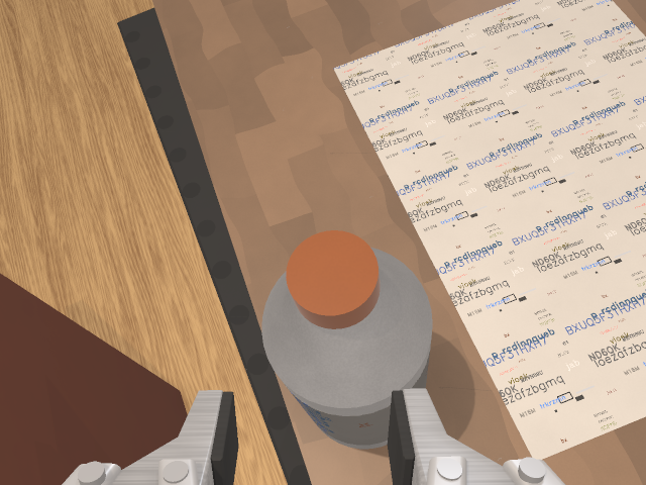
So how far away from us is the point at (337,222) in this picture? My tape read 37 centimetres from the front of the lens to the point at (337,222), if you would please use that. That's 37 centimetres.
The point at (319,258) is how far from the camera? The depth is 19 centimetres.
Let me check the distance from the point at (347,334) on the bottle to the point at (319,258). 3 centimetres
